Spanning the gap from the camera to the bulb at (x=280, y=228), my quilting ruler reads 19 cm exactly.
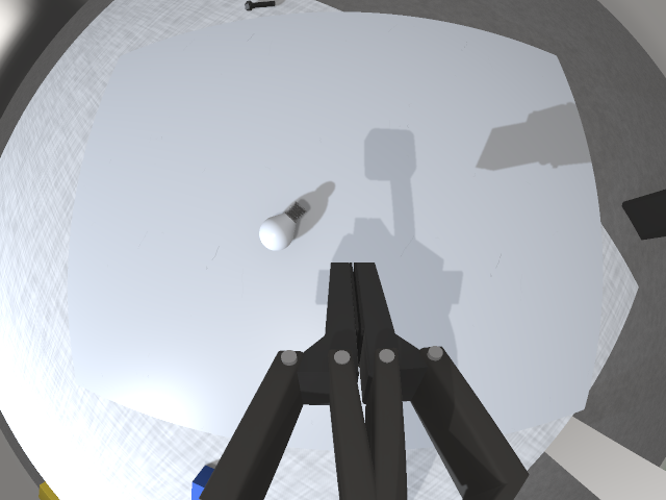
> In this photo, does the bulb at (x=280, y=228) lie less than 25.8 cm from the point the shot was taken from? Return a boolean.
true
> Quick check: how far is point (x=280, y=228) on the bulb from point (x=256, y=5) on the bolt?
roughly 27.9 cm
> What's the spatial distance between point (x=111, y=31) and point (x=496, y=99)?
roughly 56.8 cm
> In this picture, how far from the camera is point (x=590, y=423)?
roughly 95.8 cm
